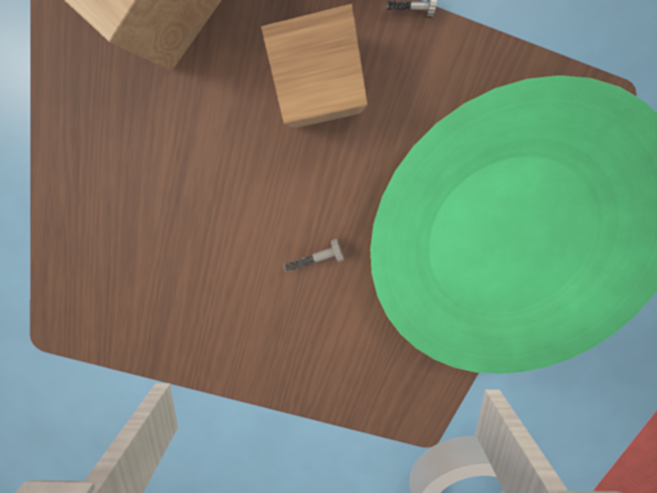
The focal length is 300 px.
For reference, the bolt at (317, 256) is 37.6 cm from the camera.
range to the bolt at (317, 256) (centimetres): 37.6
